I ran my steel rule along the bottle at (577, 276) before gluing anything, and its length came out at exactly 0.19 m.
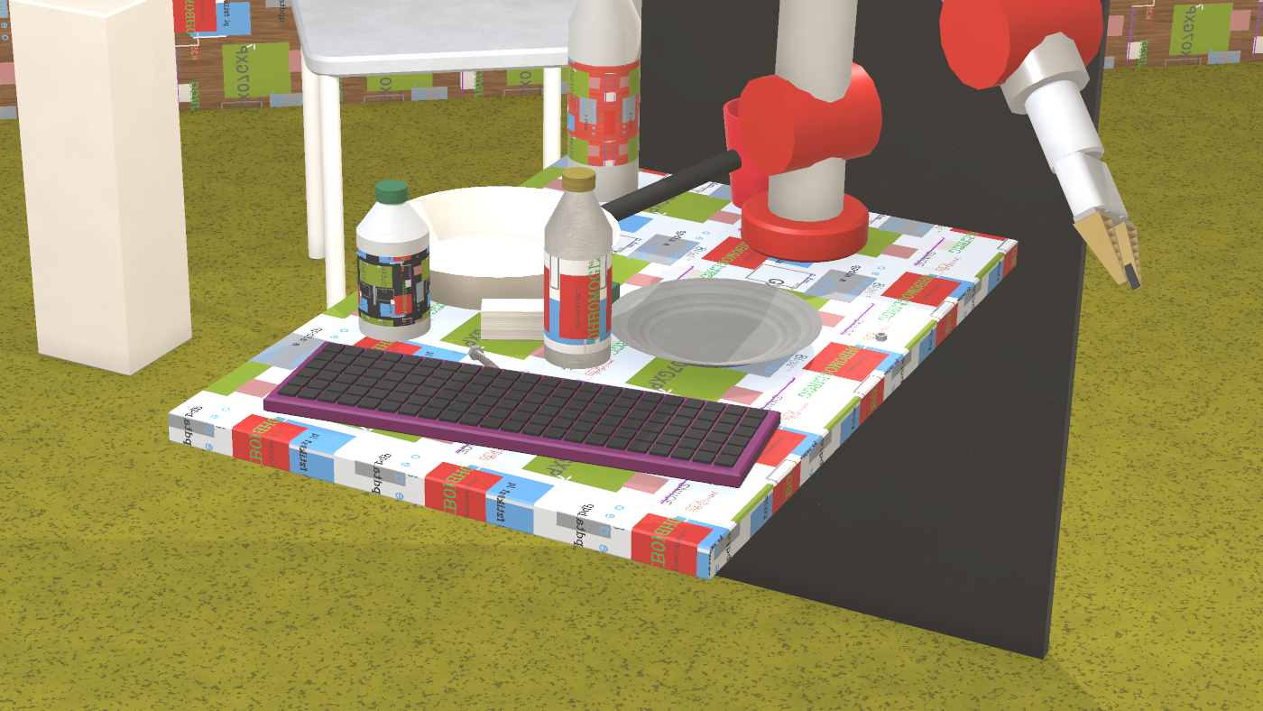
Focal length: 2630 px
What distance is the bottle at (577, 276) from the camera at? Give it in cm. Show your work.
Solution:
Actual span ≈ 19.0 cm (given)
Endpoints: (578, 167), (578, 368)
Span in the image = 368 − 167 = 201 px
Depth = focal length × actual span / span in the image = 2630 × 19.0 / 201 = 248.6 cm
